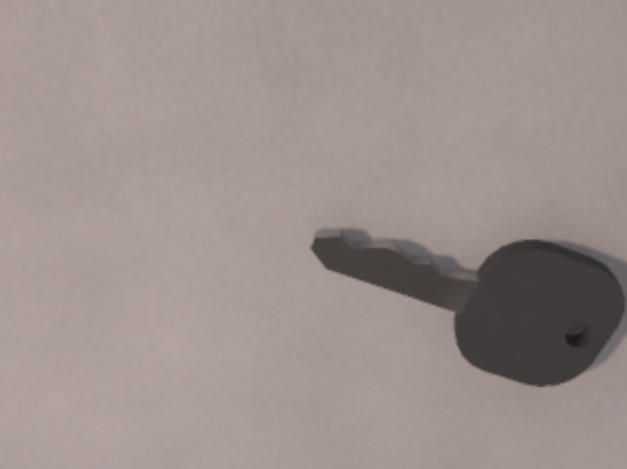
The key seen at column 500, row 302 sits 0.1 m from the camera.
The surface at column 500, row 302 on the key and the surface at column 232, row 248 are 0.038 m apart.
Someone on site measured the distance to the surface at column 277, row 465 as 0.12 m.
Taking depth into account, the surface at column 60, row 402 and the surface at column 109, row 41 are 0.058 m apart.
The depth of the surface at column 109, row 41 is 0.09 m.
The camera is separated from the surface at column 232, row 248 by 0.101 m.
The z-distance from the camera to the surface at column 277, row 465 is 0.12 m.
